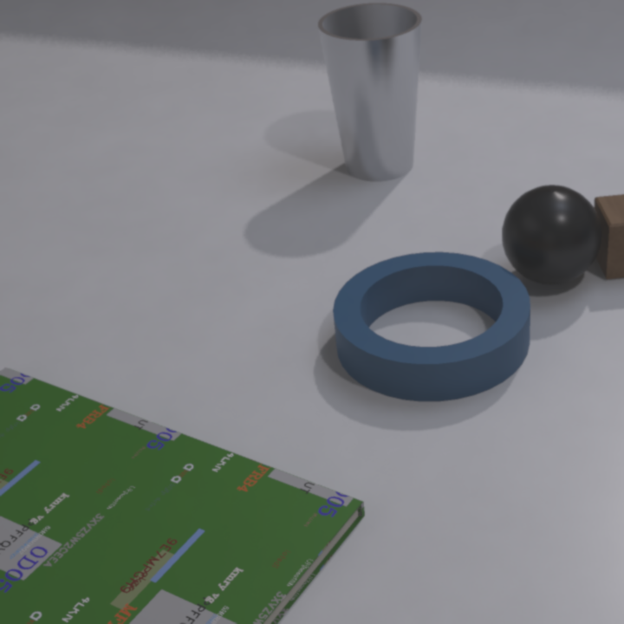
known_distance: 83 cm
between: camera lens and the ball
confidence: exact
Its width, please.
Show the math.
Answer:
Depth ≈ 83.0 cm (from the question)
Edge pixels: (516, 270), (587, 199)
Size in the image = √((587 - 516)² + (270 - 199)²) = 100 px
Focal length ≈ 1130 px
Physical size = depth · size in the image / focal length = 83.0 · 100 / 1130 = 7.3 cm
